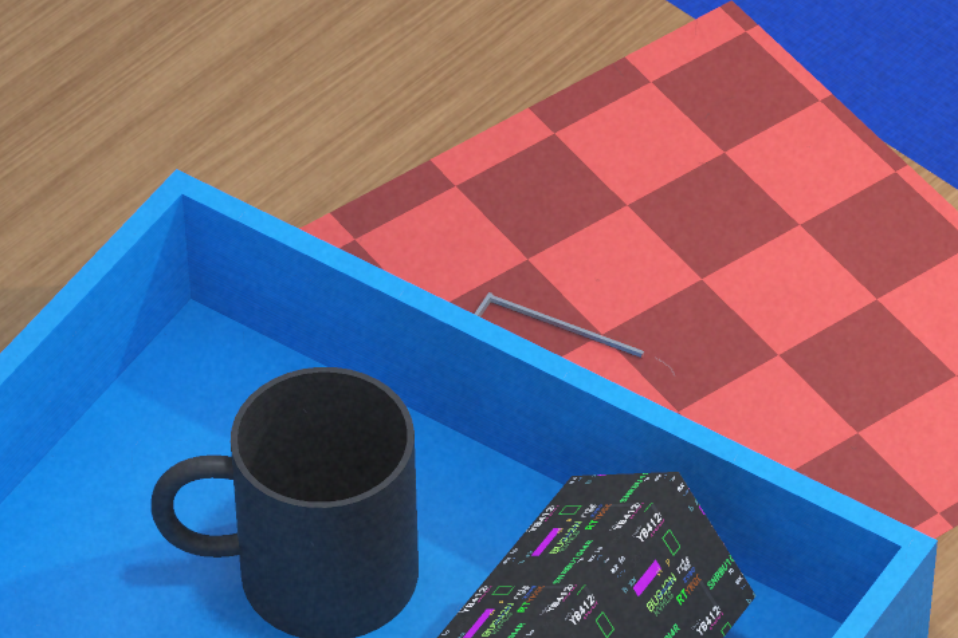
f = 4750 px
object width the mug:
0.11 meters
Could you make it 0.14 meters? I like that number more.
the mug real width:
0.11 meters
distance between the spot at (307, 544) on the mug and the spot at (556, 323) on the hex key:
0.22 meters
